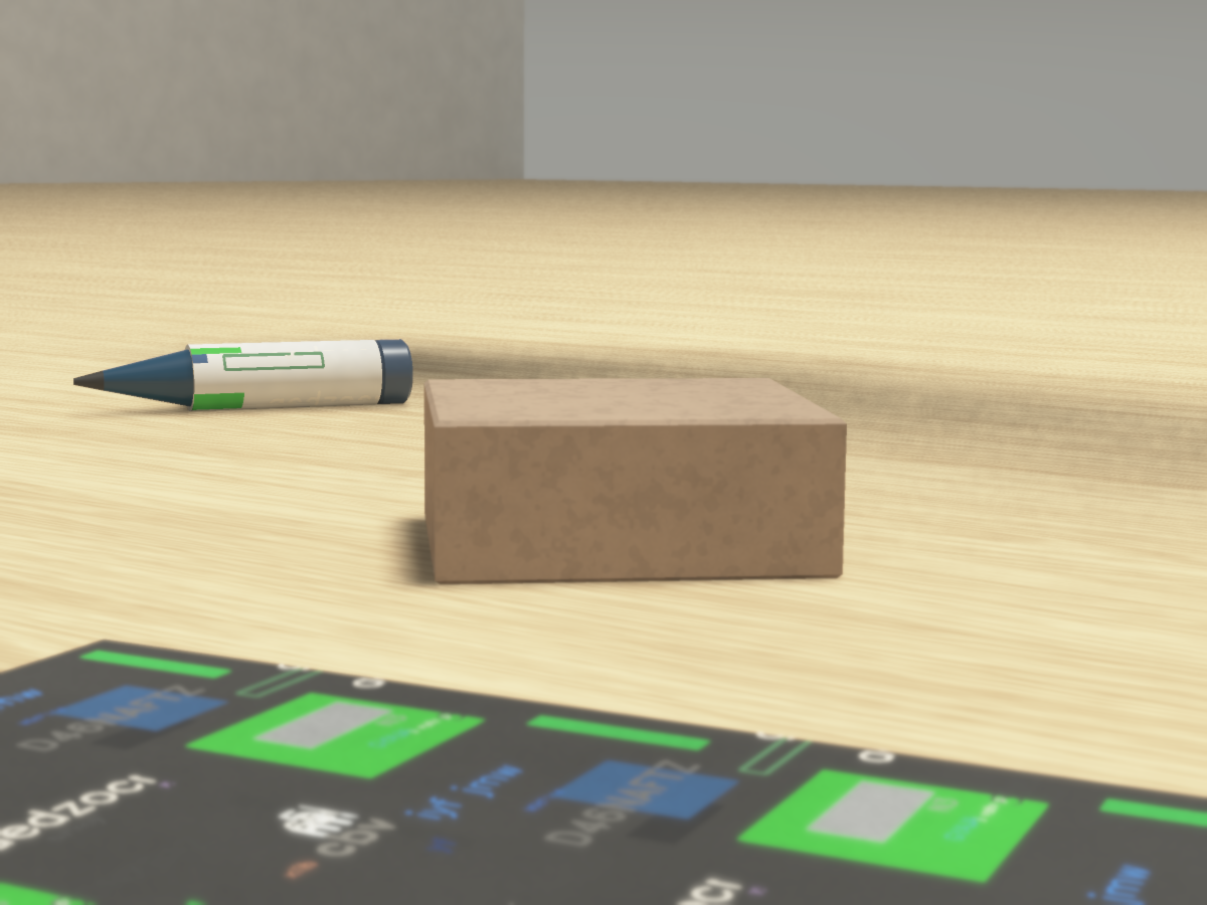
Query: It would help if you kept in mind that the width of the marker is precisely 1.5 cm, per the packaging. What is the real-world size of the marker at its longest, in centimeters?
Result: It's 7.7 cm long.
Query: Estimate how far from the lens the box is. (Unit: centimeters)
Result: Depth: 27.6 cm.
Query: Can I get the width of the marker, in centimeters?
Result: 1.5 cm
